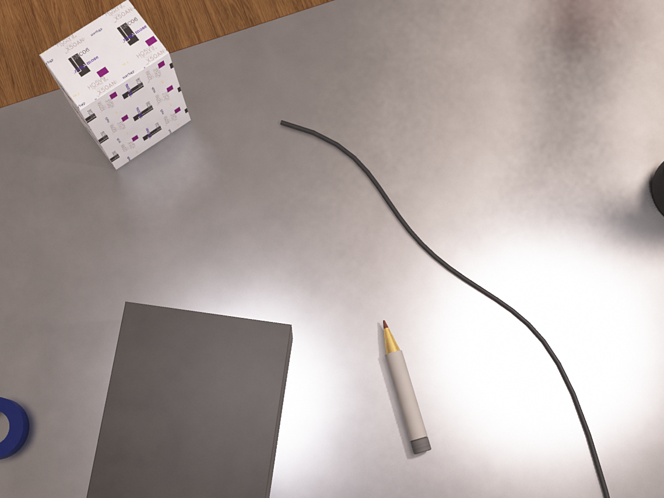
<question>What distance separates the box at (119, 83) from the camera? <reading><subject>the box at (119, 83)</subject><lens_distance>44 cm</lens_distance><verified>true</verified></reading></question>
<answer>44 cm</answer>
